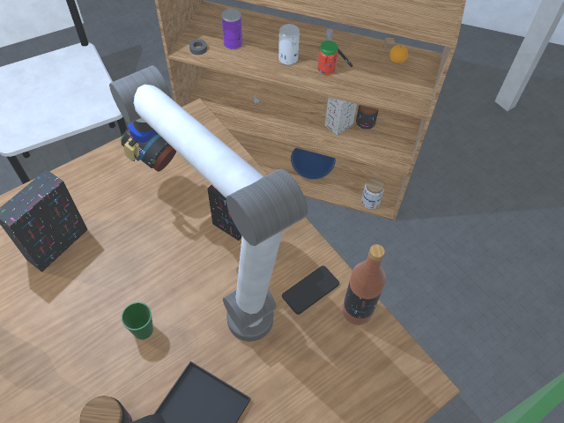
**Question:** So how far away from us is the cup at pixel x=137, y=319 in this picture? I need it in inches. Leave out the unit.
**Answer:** 53.6

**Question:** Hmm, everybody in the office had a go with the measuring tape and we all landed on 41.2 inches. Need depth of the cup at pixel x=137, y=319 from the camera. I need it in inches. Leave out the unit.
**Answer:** 41.2

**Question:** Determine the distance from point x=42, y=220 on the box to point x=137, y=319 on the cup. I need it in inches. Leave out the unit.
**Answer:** 9.8

